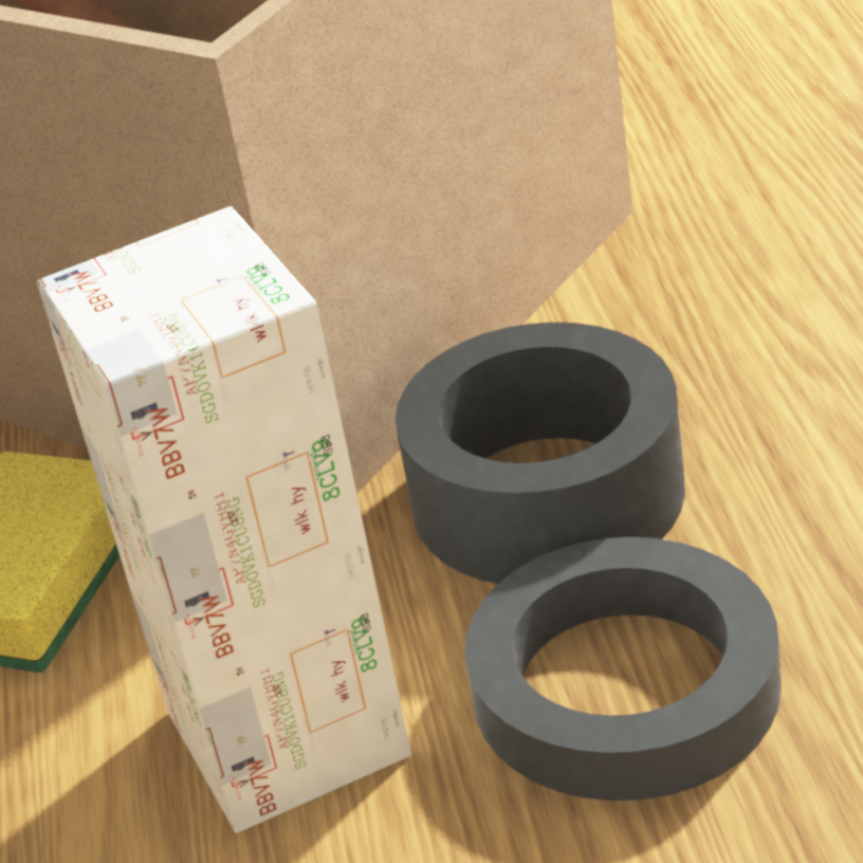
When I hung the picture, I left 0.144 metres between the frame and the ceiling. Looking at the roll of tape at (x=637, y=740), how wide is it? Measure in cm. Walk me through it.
Depth ≈ 73.1 cm
Opposite edges: (472, 694), (778, 643)
Apparent size = sqrt((778 - 472)^2 + (694 - 643)^2) = 310 px
Focal length ≈ 2070 px
Actual size = depth * apparent size / focal length = 73.1 * 310 / 2070 = 10.9 cm
